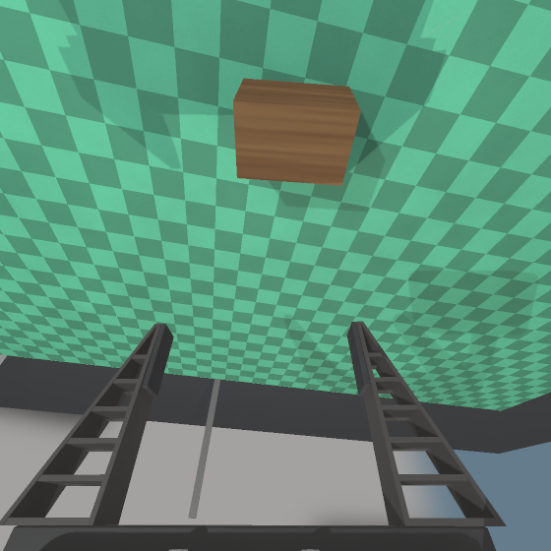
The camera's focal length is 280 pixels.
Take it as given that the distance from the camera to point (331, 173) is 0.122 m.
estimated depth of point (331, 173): 0.122 m
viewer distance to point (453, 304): 0.24 m
